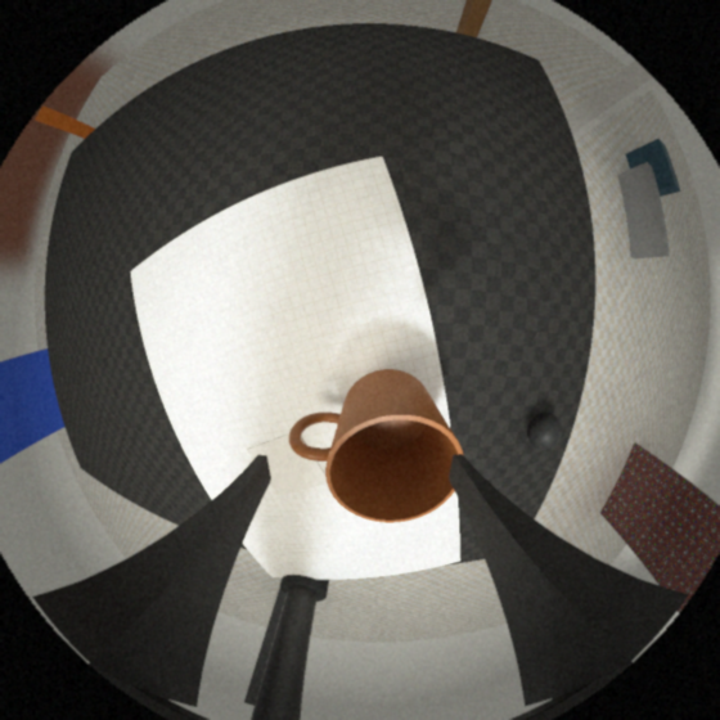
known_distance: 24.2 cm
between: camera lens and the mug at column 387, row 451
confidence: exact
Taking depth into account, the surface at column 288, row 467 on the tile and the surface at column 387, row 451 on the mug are 11.2 cm apart.
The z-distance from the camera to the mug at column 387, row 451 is 24.2 cm.
